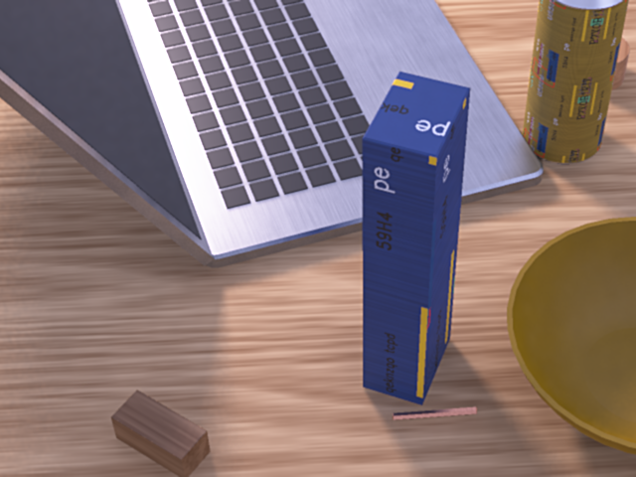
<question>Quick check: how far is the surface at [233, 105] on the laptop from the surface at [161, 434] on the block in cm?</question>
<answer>roughly 27.4 cm</answer>
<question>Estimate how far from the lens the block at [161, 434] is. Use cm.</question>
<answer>roughly 66.5 cm</answer>
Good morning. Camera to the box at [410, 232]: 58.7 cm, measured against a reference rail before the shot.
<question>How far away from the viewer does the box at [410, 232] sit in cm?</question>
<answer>58.7 cm</answer>
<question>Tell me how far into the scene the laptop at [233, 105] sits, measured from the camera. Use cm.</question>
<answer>roughly 84 cm</answer>
